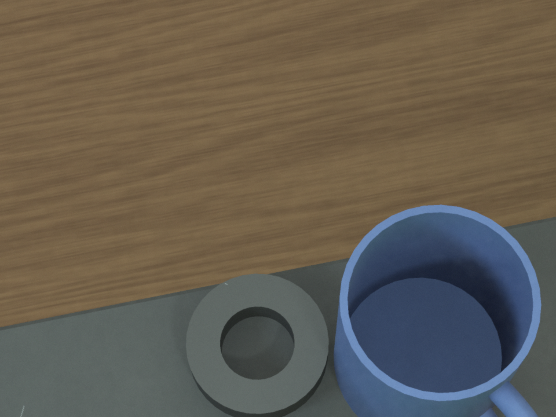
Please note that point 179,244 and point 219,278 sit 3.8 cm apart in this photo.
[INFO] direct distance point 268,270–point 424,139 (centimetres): 15
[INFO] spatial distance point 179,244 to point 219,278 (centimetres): 3.8
